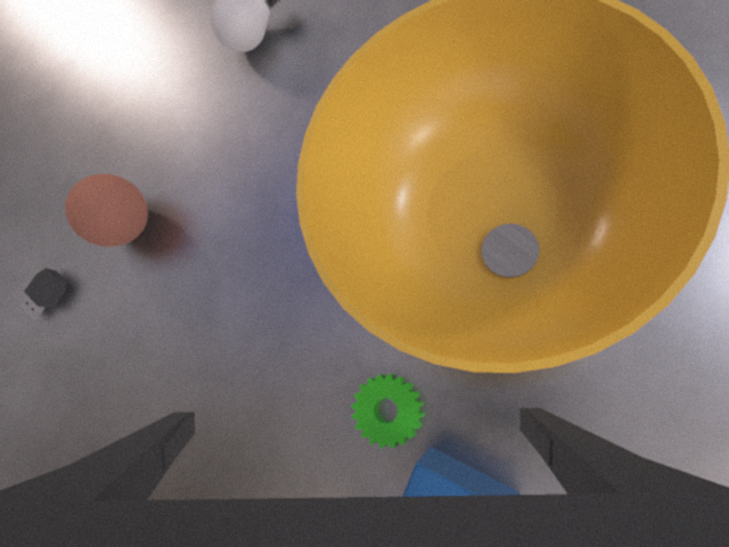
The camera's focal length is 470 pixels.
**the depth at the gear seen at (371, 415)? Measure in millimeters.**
210 millimetres

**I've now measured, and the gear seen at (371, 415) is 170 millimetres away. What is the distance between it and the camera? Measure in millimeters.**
170 millimetres

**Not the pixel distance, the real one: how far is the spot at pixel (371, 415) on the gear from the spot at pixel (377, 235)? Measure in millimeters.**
66 millimetres

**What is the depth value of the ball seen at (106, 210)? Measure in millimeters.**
195 millimetres

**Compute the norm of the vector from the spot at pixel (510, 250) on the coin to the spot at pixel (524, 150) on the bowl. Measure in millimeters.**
39 millimetres

